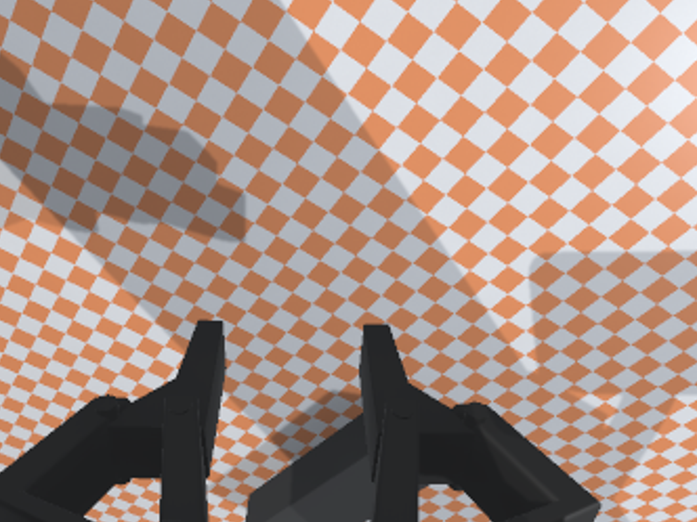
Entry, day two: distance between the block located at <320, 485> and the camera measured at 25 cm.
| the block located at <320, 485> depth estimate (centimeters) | 25 |
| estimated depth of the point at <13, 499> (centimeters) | 10.7 |
